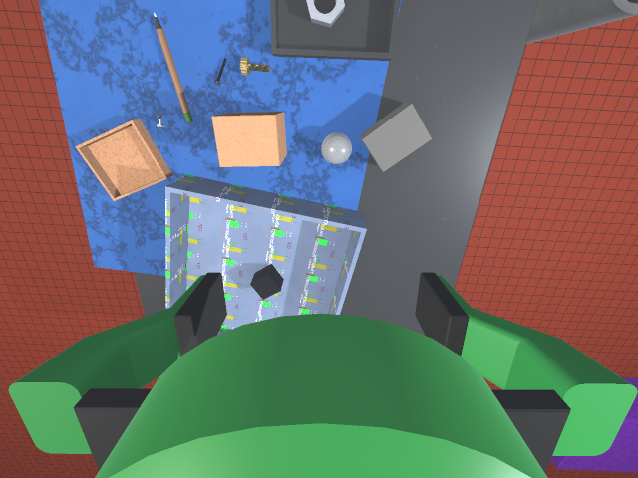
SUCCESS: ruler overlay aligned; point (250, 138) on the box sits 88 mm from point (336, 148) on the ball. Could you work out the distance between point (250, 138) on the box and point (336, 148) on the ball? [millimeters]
88
